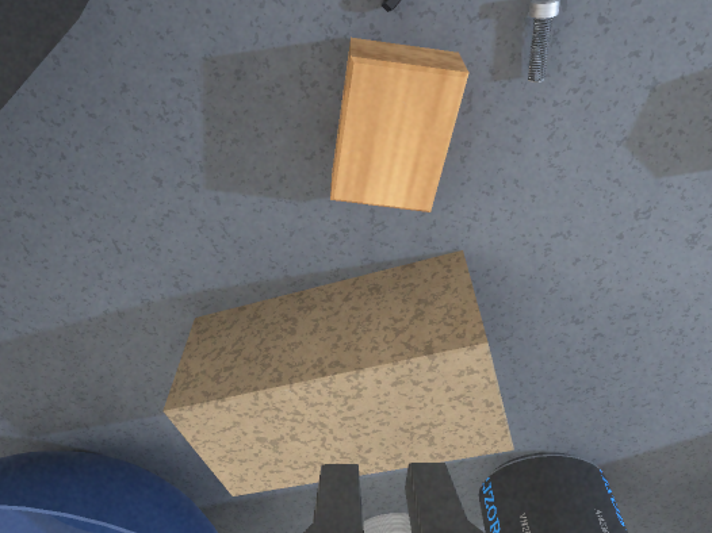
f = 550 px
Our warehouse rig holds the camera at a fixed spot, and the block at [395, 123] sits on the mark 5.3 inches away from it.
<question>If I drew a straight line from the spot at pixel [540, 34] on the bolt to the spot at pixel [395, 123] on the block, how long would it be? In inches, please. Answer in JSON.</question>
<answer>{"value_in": 1.6}</answer>
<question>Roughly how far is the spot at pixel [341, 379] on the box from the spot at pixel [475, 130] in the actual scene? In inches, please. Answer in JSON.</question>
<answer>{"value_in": 3.1}</answer>
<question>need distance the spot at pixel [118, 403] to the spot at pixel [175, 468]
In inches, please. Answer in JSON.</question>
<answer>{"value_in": 1.9}</answer>
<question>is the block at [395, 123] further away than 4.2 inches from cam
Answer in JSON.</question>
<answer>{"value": true}</answer>
